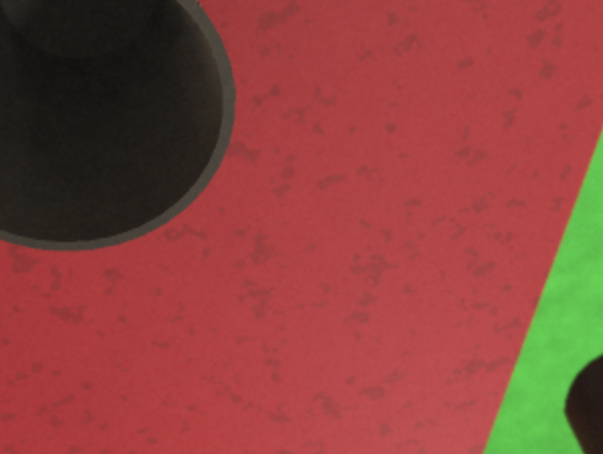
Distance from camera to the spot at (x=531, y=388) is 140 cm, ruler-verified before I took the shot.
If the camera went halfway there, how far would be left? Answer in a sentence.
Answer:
It works out to 70 cm.
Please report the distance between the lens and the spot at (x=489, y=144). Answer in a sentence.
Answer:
Relative to the camera, the spot at (x=489, y=144) sits at a depth of 29.3 cm.
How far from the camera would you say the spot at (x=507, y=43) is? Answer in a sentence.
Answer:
The camera is separated from the spot at (x=507, y=43) by 27.4 cm.
